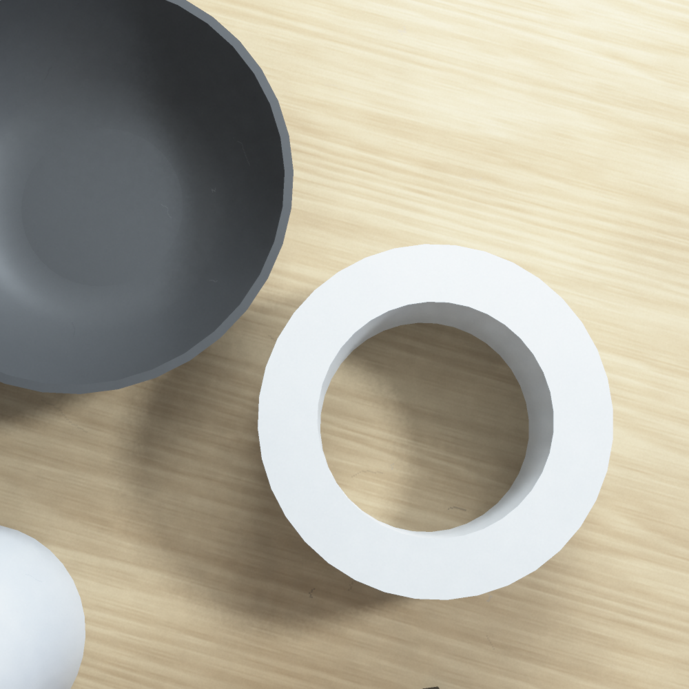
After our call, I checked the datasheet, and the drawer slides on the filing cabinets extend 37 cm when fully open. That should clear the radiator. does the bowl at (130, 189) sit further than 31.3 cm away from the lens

yes

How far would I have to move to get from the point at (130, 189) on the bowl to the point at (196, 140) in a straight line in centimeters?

3 cm

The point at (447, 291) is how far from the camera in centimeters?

36.2 cm

